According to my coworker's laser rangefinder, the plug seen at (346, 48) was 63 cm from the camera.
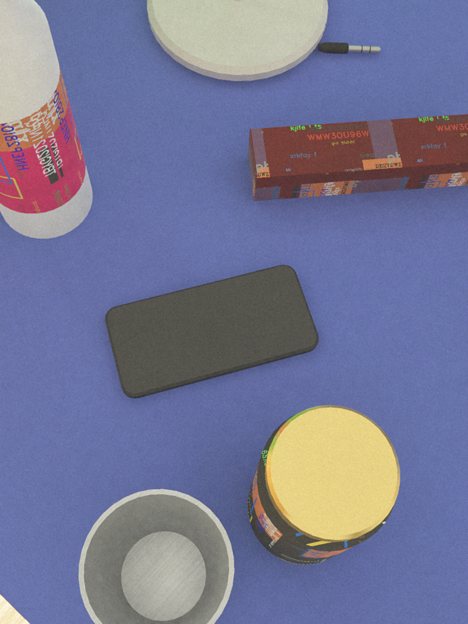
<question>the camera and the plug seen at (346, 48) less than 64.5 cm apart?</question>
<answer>yes</answer>
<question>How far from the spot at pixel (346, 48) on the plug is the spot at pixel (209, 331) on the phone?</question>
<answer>28.1 cm</answer>
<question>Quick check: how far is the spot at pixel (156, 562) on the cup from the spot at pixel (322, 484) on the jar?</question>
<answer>16 cm</answer>
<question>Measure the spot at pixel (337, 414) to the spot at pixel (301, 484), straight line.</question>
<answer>4 cm</answer>
